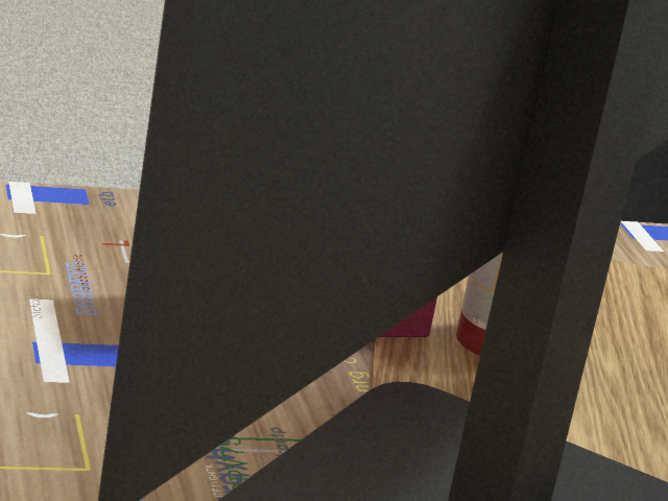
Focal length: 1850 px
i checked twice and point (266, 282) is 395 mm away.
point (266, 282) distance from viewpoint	395 mm.
